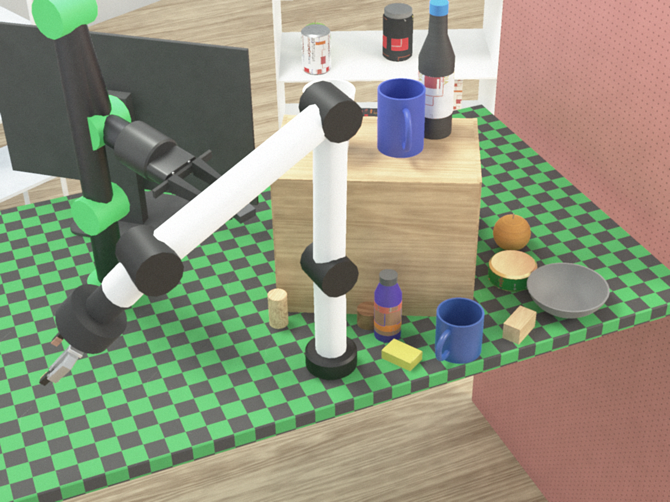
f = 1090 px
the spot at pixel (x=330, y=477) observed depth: 2.8 m
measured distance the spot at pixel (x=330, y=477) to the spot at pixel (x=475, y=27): 2.9 m
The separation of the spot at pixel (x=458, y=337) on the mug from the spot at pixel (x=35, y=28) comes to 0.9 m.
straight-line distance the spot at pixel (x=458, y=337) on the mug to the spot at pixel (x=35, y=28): 0.9 m
